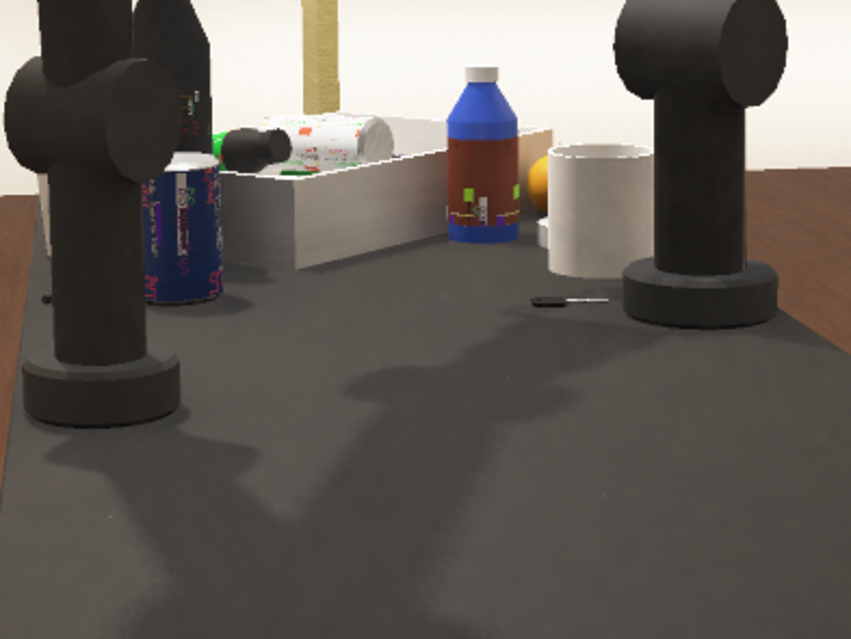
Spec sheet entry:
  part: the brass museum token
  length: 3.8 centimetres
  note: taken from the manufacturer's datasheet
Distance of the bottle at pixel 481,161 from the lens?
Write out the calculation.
True size ≈ 15.3 cm
Endpoints: (482, 66), (482, 241)
Size in the image = 241 - 66 = 175 px
Focal length ≈ 2170 px
Distance from the camera = focal length × true size / size in the image = 2170 × 15.3 / 175 = 189.7 cm
